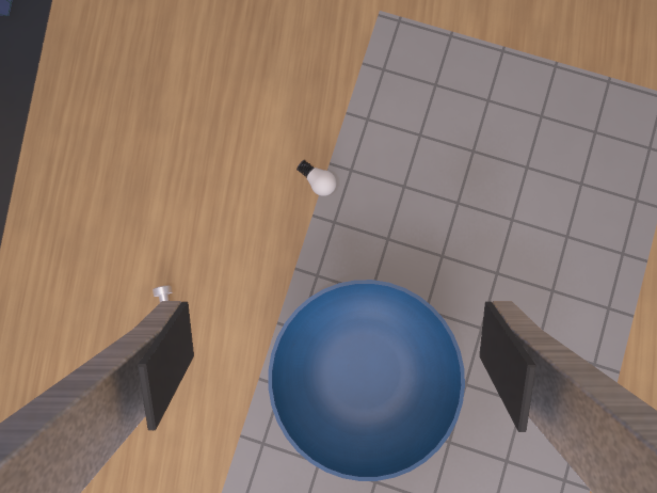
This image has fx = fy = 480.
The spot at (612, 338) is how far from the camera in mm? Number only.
404
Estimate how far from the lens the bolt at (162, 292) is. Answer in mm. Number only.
401
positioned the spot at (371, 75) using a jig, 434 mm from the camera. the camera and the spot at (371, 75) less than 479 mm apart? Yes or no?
Yes.
